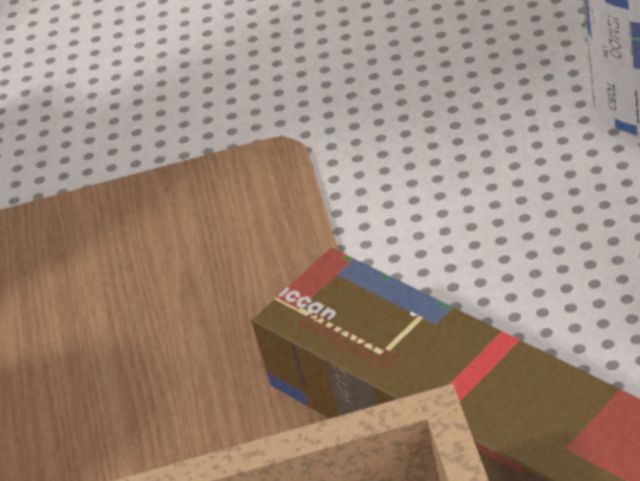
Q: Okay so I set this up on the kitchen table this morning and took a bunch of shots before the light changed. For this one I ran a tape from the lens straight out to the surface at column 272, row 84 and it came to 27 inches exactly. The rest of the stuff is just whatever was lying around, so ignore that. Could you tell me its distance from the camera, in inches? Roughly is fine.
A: 27 inches.
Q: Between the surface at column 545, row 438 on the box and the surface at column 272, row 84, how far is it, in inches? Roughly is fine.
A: Straight line: 9 inches.
